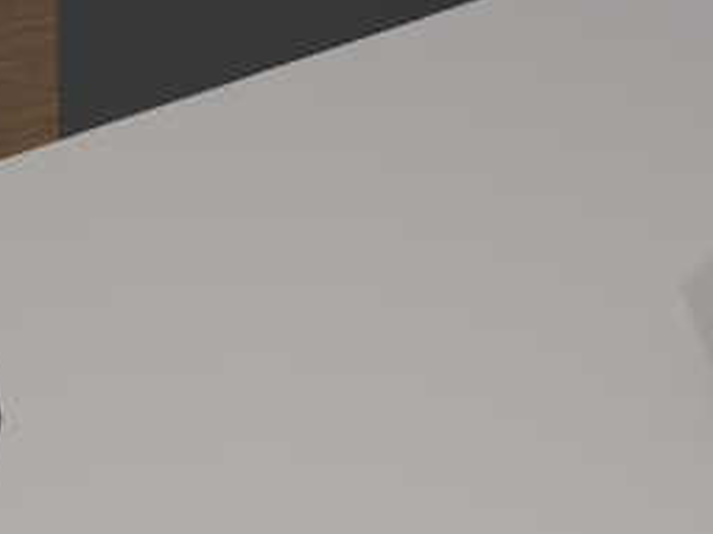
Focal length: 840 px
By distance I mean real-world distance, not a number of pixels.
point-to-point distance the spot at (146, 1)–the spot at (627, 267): 20 centimeters
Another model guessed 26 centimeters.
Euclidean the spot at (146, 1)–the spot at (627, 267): 20 centimeters
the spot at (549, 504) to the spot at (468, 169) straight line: 10 centimeters
